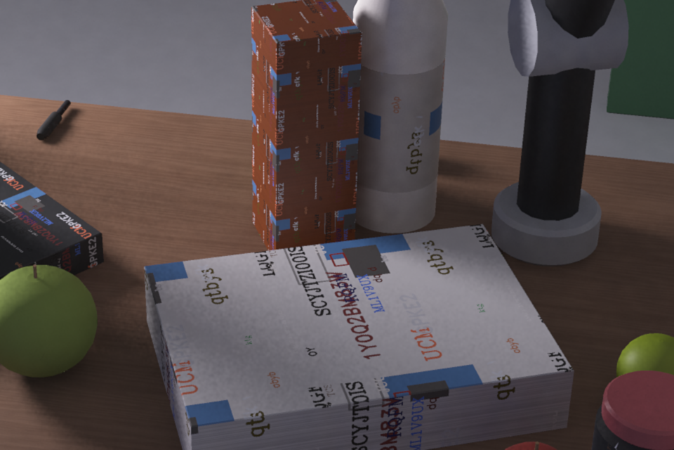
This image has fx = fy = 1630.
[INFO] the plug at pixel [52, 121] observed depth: 59.3 in
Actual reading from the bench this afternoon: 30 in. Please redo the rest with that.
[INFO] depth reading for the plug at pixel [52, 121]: 30 in
